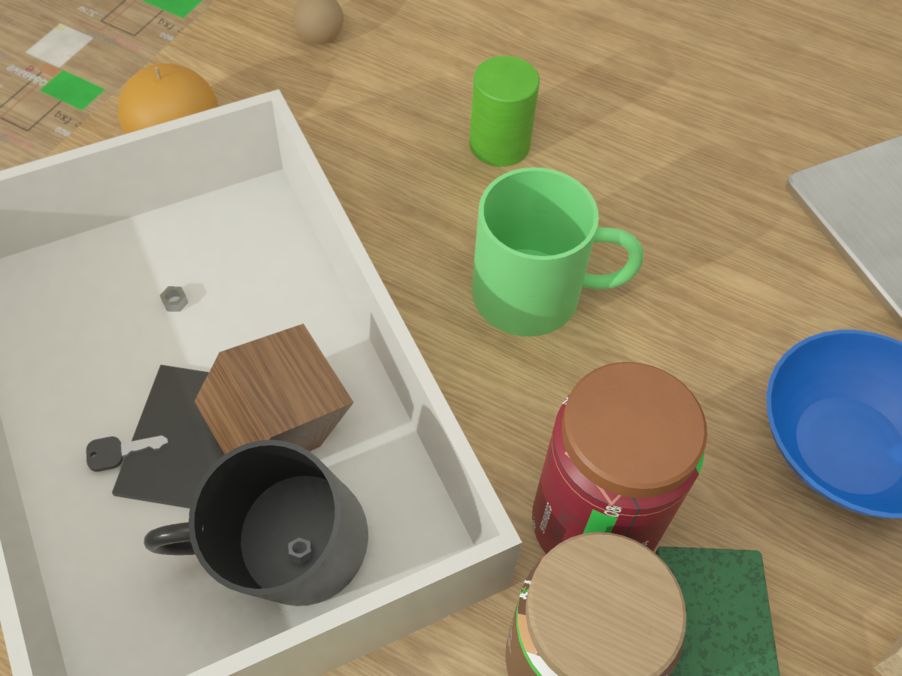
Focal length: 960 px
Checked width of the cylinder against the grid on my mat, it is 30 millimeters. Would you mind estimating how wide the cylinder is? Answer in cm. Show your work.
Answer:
Physical size ≈ 3.0 cm, as given
No estimate is needed, so the answer is 3.0 cm.
